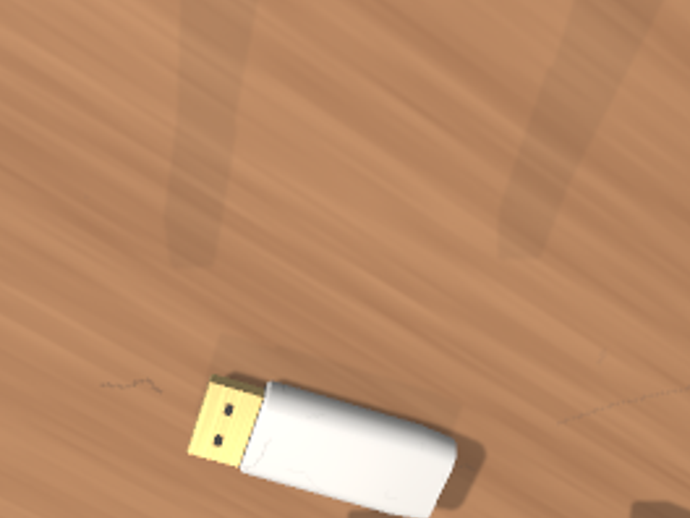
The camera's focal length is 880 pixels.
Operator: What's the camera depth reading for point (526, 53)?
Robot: 12.3 cm
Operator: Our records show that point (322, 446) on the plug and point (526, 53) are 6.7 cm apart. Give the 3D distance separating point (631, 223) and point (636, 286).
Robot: 1.1 cm
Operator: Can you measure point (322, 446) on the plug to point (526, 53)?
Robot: 6.7 cm
